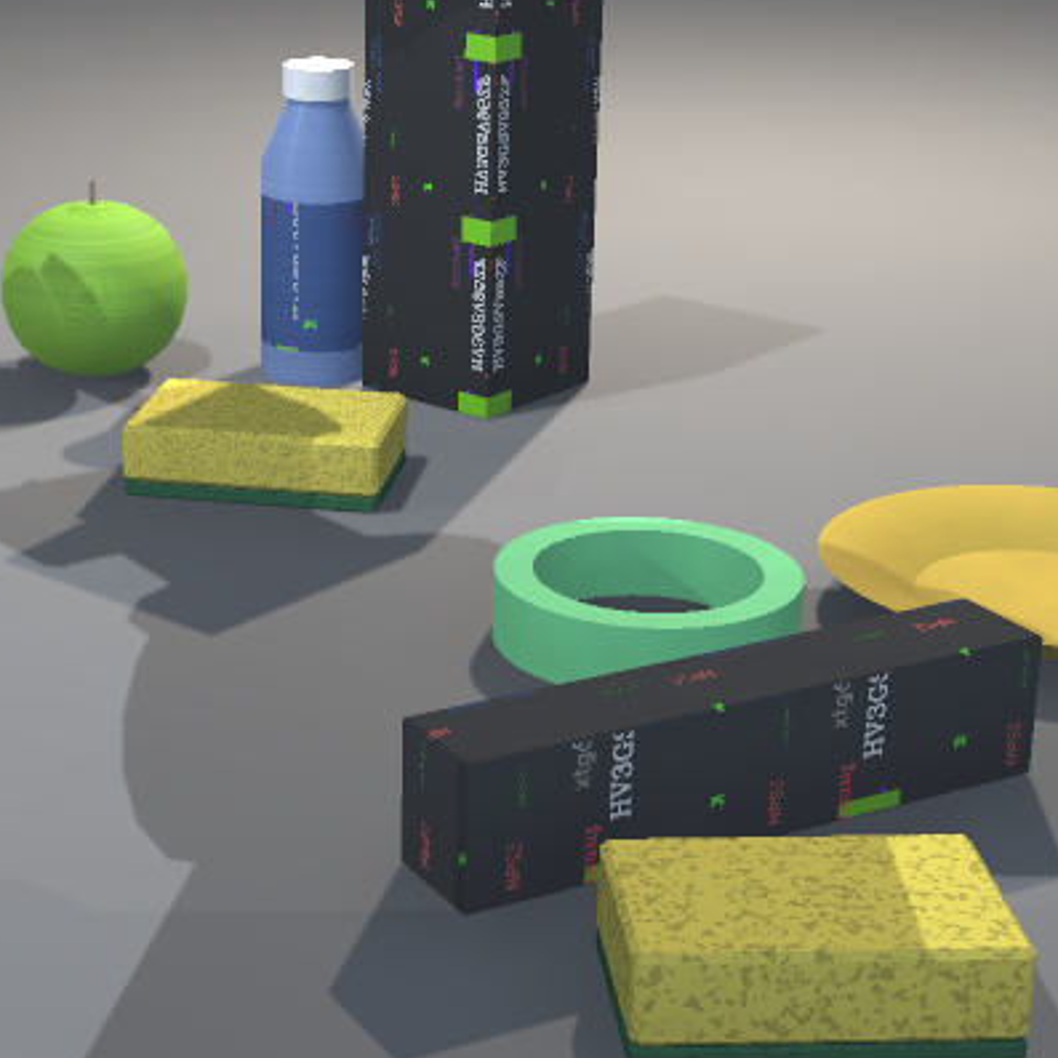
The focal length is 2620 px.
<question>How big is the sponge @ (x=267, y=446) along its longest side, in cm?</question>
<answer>close to 10.7cm</answer>
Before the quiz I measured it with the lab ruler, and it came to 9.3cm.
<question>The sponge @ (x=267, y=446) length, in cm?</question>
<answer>9.3cm end to end.</answer>
